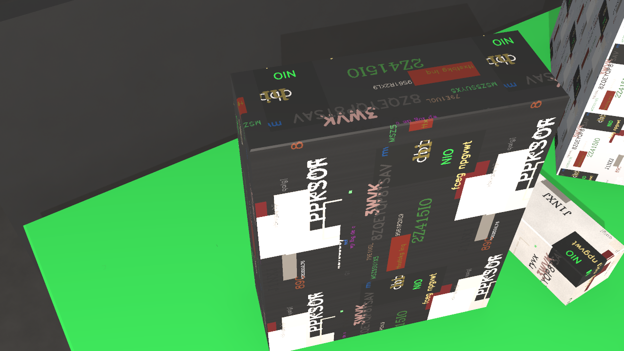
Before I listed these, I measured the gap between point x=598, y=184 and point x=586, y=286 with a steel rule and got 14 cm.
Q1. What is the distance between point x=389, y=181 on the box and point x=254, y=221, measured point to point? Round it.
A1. 9 cm

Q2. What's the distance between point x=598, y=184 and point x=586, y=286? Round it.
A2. 14 cm

